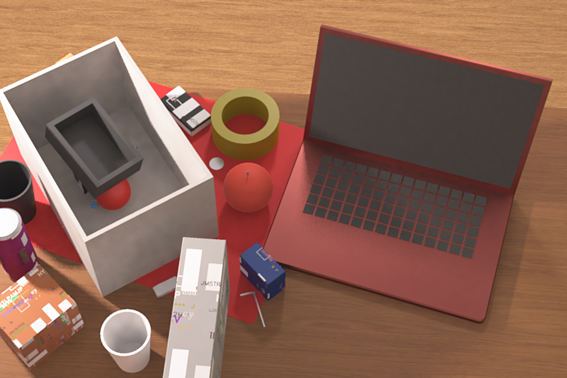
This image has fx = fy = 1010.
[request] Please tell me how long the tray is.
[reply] 0.13 m or so.
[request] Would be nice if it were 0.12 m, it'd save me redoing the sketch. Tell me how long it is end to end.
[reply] It measures roughly 0.13 m.
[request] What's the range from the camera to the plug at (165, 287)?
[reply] I'd say 1.5 m.
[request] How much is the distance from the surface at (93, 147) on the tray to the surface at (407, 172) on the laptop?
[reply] 0.49 m or so.
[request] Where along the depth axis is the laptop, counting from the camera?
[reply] 1.59 m or so.
